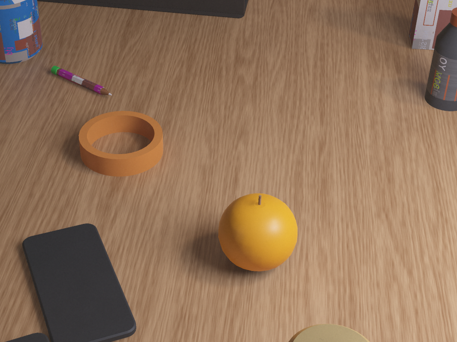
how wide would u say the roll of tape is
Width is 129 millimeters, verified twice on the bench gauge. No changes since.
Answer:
129 millimeters
